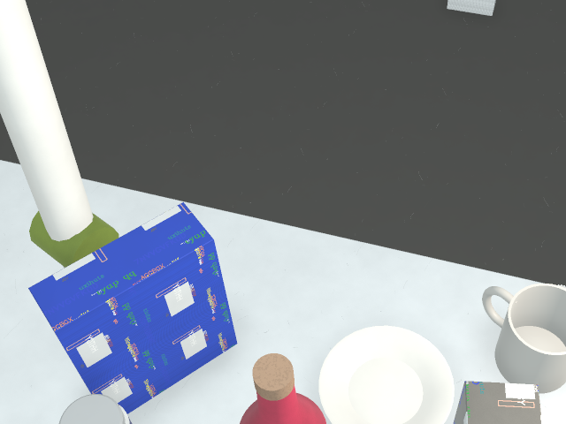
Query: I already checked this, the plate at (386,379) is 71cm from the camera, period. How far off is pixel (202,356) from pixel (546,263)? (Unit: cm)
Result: 94.7cm
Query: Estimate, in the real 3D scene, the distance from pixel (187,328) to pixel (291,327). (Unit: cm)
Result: 11.8cm
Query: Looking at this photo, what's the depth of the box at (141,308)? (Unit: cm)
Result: 61.6cm
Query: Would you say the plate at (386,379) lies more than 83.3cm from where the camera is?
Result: No
